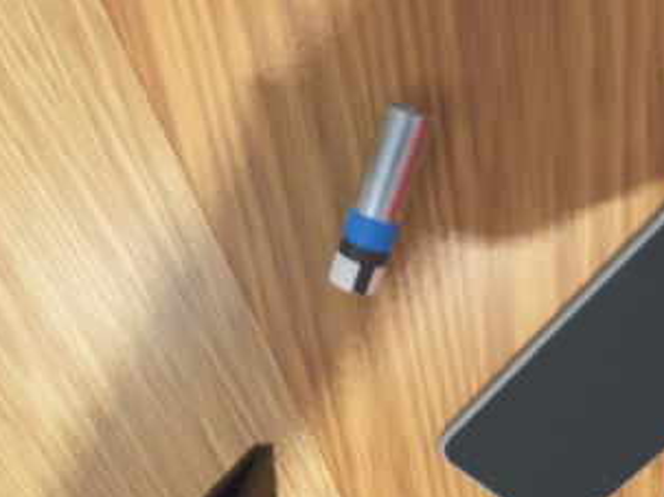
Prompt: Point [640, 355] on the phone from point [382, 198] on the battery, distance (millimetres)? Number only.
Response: 115

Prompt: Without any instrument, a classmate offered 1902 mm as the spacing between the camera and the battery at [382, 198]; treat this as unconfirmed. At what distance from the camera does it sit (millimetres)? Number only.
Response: 211

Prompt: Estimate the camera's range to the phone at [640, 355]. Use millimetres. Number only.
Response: 220

